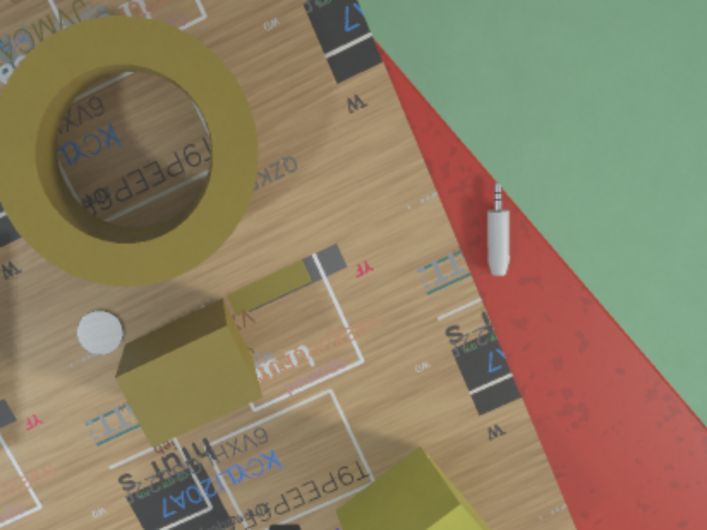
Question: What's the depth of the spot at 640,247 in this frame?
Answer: roughly 1448 mm

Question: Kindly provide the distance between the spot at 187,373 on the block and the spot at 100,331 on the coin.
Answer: roughly 66 mm

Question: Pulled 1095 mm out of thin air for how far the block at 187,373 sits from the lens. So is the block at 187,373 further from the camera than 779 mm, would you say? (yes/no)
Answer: no

